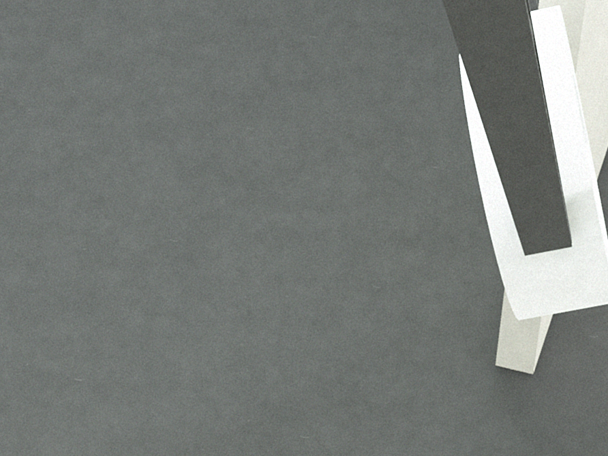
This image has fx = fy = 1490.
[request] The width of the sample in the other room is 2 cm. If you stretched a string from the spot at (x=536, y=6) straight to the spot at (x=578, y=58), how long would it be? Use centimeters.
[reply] 120
